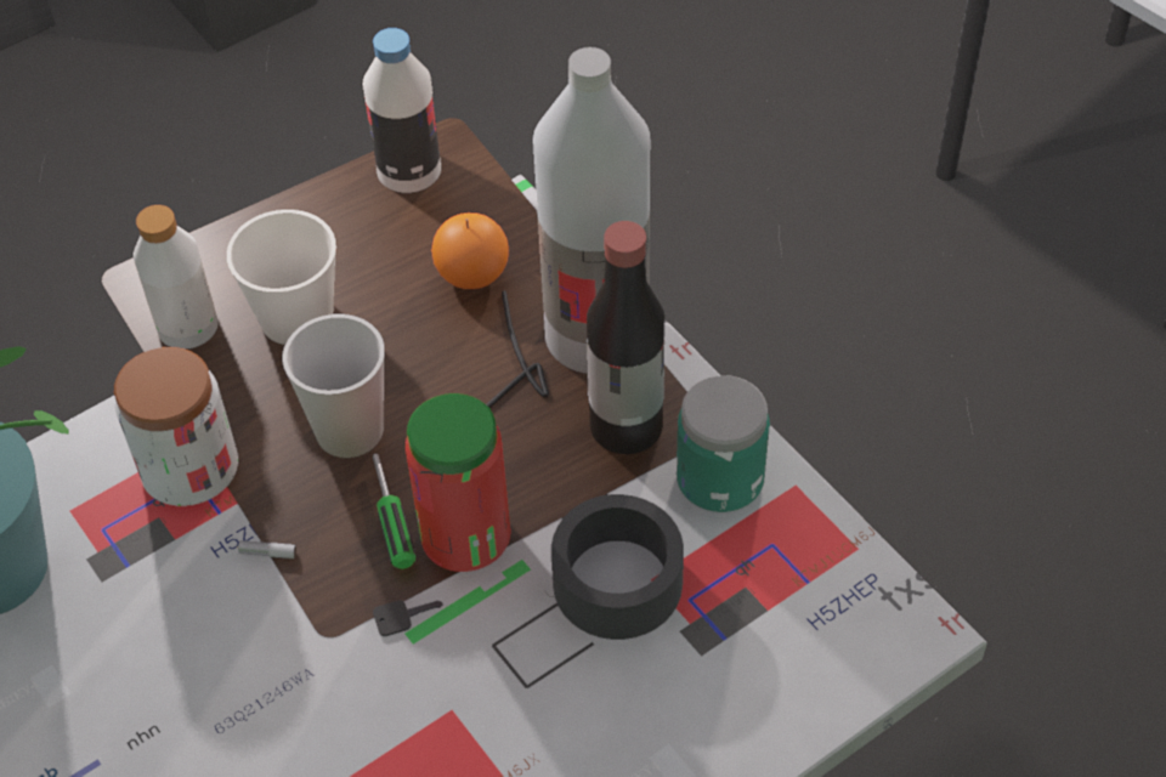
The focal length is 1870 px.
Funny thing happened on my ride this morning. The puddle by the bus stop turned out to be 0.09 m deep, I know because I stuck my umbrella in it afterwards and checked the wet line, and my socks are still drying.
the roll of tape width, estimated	0.1 m.
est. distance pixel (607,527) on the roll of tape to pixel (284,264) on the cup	0.38 m.
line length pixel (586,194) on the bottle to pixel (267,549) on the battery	0.37 m.
